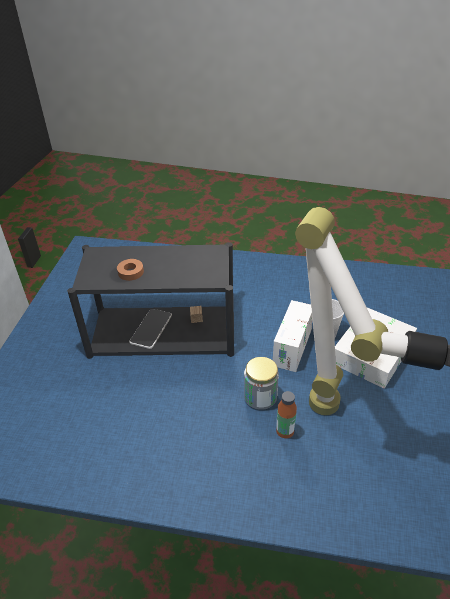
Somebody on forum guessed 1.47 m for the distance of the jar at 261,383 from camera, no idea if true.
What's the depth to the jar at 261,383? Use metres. That's 1.32 m.
